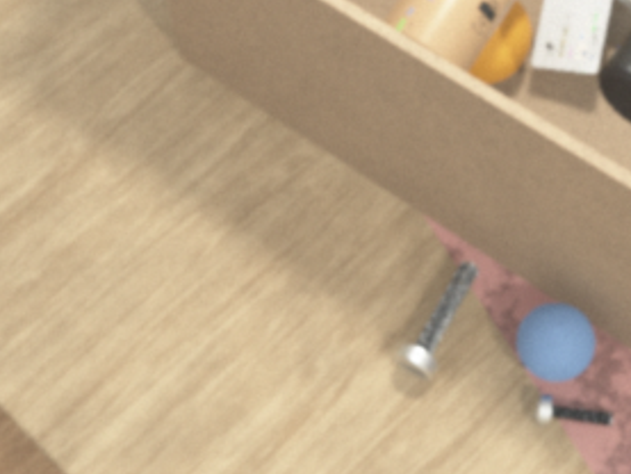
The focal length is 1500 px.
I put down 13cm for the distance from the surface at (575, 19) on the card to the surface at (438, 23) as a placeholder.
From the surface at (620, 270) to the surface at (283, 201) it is 28.7cm.
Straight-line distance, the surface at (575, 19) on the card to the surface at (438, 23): 15.4cm.
